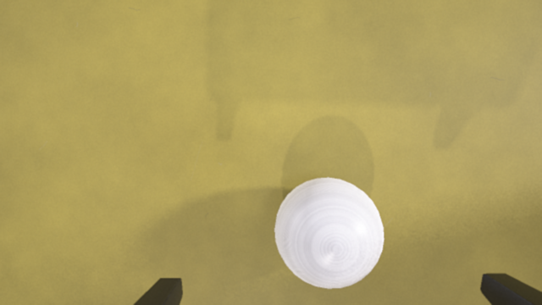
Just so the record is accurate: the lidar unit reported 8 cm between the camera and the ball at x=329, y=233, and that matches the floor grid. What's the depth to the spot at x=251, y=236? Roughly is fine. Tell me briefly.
Measured from the camera, the spot at x=251, y=236 is 12 cm away.

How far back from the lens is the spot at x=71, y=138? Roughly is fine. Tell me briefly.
The distance between the lens and the spot at x=71, y=138 is 12 cm.

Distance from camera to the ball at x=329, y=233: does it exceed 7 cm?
yes

